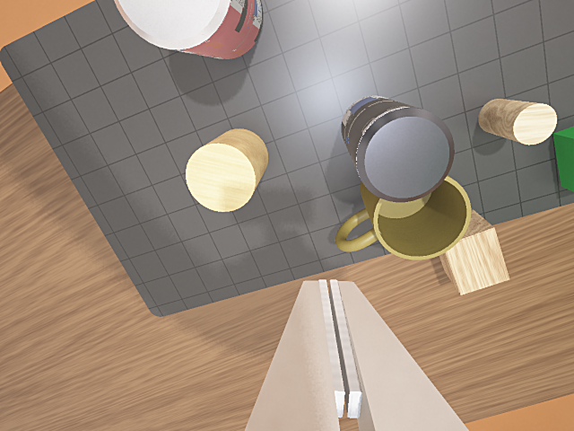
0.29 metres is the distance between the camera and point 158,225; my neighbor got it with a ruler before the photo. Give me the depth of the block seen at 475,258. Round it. The depth is 0.24 metres.
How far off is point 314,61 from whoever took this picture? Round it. Depth: 0.23 metres.
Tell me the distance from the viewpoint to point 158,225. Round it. 0.29 metres, as you mentioned.
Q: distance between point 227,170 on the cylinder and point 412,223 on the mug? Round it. I get 0.14 metres.
